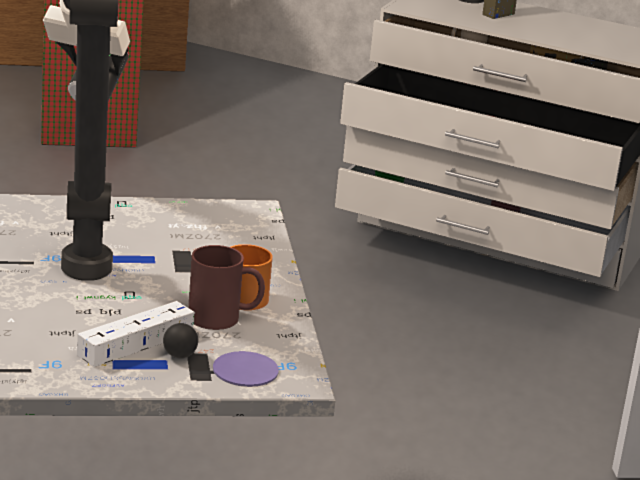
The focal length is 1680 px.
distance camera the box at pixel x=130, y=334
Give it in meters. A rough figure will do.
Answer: 2.5
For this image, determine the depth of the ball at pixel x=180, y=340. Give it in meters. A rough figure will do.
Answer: 2.5
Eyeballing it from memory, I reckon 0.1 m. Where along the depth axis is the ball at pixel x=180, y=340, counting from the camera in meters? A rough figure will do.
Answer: 2.5
